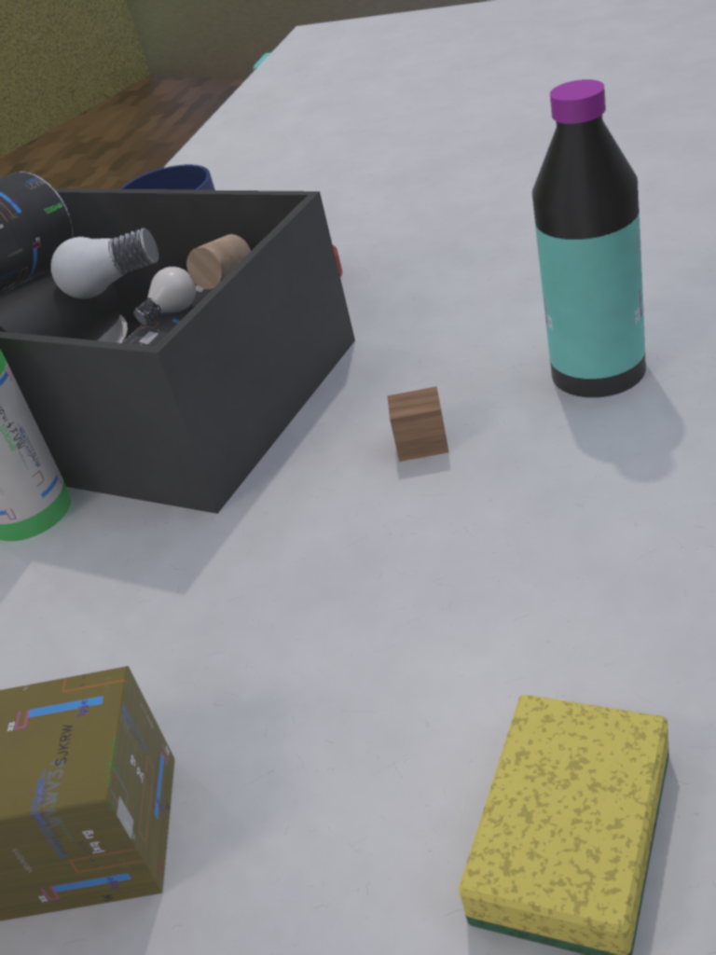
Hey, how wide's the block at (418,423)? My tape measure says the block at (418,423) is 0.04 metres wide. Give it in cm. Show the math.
Real size = 4.0 cm (given)
So the width is 4.0 cm.
